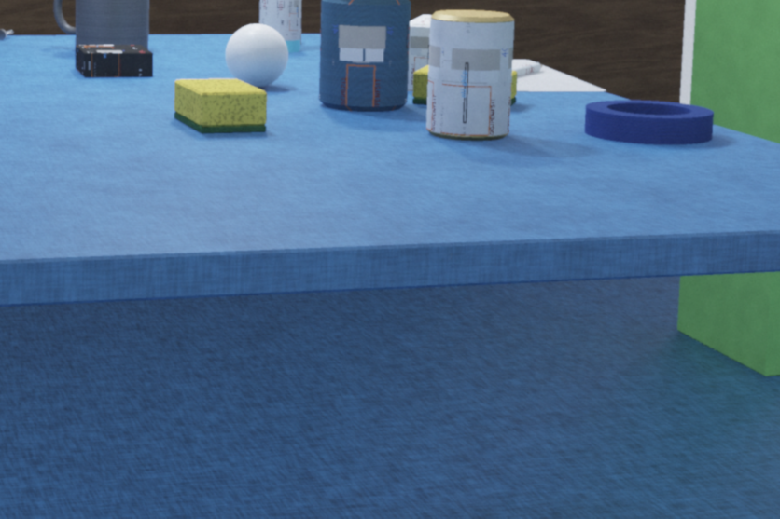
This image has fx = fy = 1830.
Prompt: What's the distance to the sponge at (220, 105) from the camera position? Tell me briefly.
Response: That's 1.62 meters.

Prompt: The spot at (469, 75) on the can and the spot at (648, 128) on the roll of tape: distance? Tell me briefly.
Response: Around 0.17 meters.

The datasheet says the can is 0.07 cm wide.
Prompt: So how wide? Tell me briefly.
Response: 0.07 cm can't be right. It looks like about 0.07 meters.

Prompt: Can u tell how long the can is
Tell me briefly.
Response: Around 0.11 meters, longest side.

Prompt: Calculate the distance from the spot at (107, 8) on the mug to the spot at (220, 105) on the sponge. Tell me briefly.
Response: About 0.59 meters.

